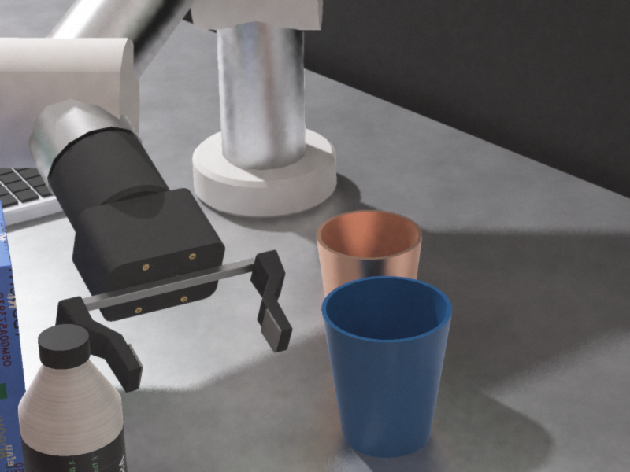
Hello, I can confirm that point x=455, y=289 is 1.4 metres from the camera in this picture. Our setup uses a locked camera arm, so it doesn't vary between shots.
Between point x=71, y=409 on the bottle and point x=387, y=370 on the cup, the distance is 0.22 metres.
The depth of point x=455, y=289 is 1.4 metres.
